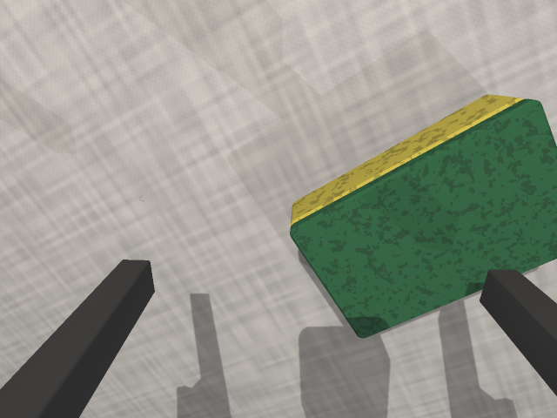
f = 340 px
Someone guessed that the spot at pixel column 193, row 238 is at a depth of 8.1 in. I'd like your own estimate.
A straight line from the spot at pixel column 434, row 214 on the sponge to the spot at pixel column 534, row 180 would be 1.2 in long.
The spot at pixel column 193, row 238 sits 6.2 in from the camera.
